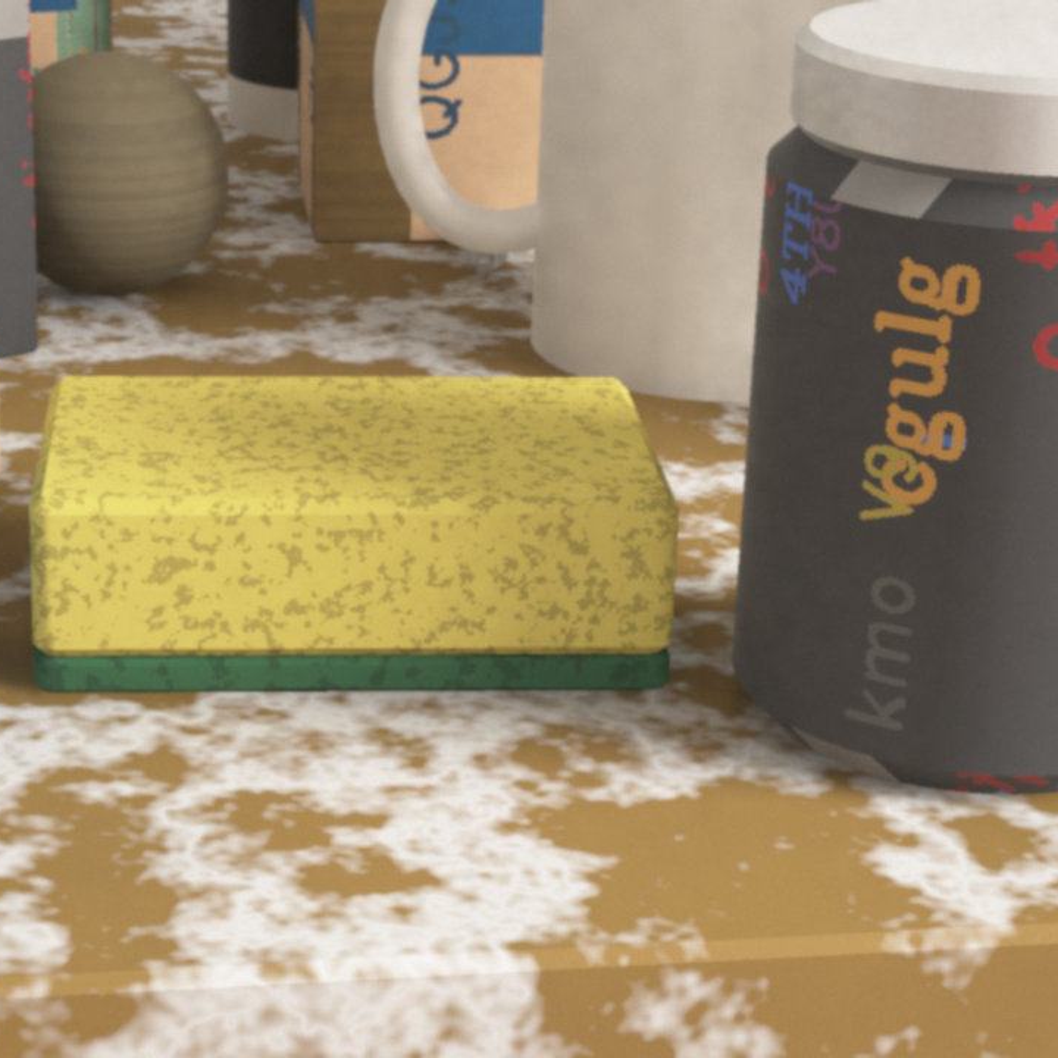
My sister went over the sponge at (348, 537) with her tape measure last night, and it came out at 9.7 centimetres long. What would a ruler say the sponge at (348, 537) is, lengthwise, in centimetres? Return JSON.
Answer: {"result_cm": 9.7}
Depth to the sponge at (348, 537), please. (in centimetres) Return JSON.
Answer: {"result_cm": 41.5}
